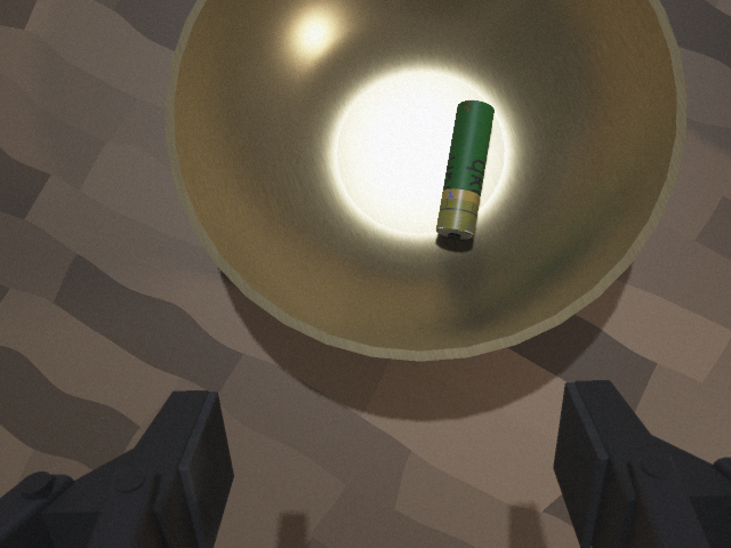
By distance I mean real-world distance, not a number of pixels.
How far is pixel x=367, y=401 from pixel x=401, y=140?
Approx. 10.2 centimeters.
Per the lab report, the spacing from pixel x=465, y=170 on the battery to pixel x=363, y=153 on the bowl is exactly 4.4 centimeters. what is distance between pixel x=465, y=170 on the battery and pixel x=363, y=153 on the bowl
4.4 centimeters.
